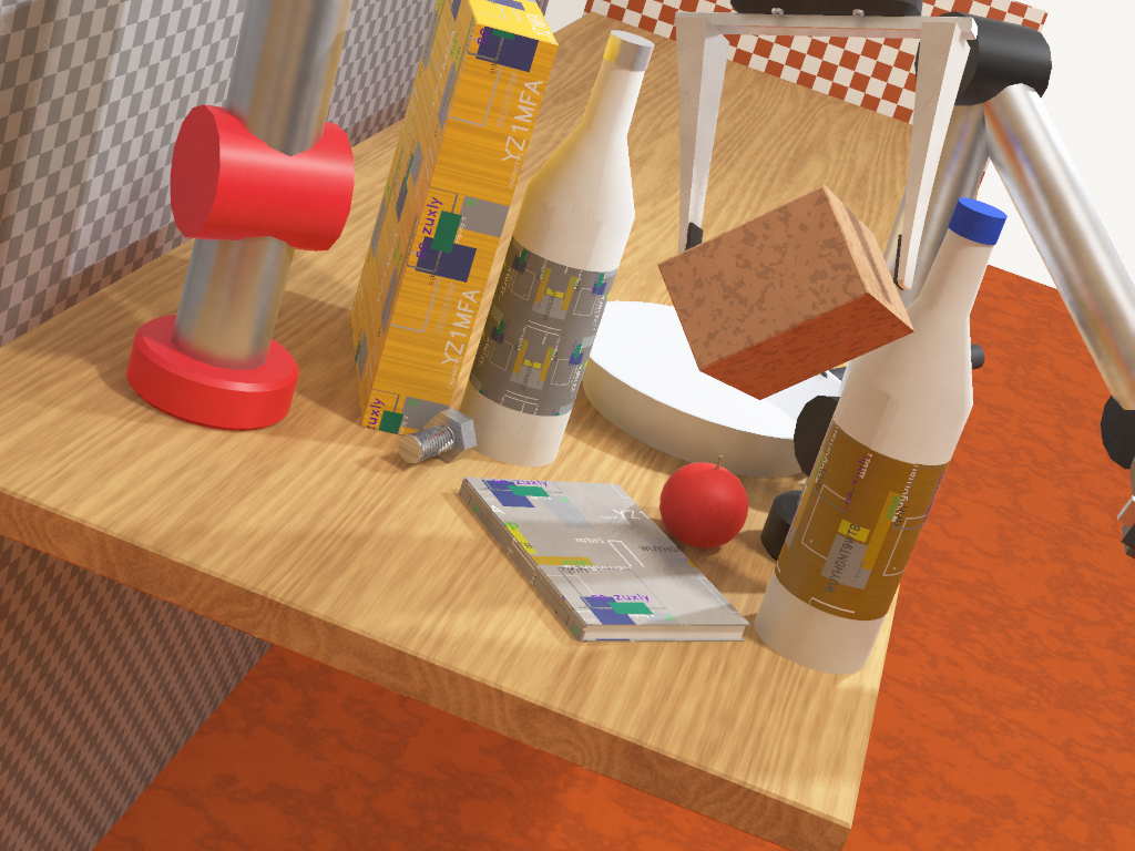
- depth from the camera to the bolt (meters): 1.34
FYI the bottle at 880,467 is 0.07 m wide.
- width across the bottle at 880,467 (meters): 0.07
